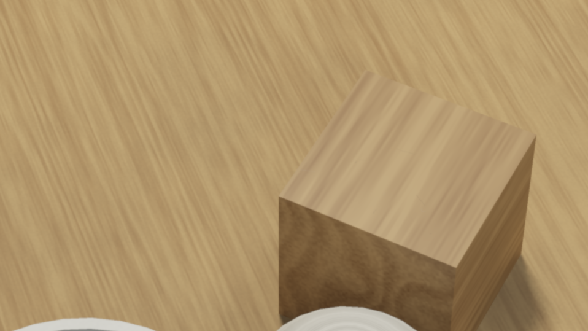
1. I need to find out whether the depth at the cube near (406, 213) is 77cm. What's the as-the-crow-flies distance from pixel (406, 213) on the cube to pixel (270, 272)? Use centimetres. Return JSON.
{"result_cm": 6.4}
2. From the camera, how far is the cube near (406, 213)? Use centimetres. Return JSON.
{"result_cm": 58.3}
